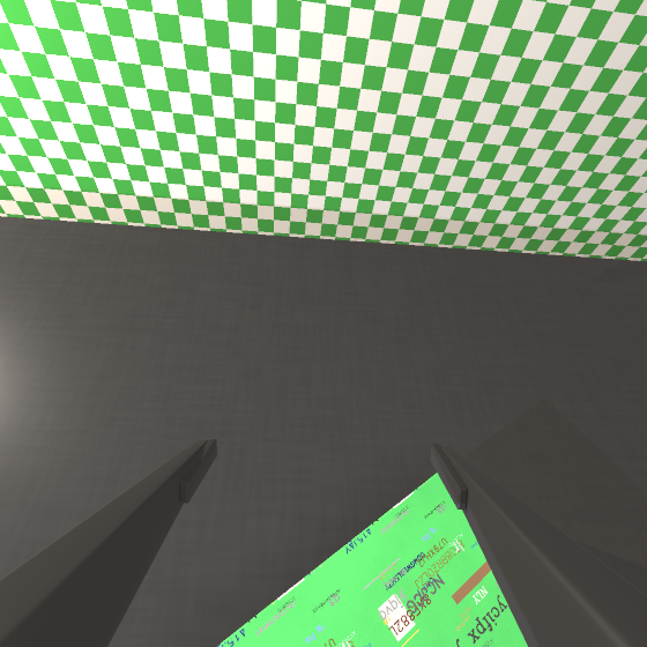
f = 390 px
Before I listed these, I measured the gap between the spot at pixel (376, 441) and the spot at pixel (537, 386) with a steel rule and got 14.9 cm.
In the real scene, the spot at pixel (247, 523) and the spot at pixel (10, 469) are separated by 15 cm, point to point.
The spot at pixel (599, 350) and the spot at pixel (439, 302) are 14.7 cm apart.
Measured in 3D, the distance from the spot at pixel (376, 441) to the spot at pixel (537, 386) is 14.9 cm.
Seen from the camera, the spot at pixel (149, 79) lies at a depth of 47.8 cm.
